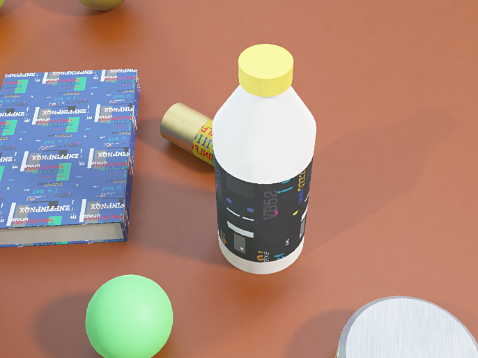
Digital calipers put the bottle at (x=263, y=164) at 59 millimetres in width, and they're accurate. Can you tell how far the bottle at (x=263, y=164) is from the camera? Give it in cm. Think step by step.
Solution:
Real size = 5.9 cm (your figure)
Opposite edges: (214, 158), (312, 158)
Apparent size = 312 − 214 = 98 px
Focal length ≈ 620 px
Distance = focal length × real size / apparent size = 620 × 5.9 / 98 = 37.3 cm
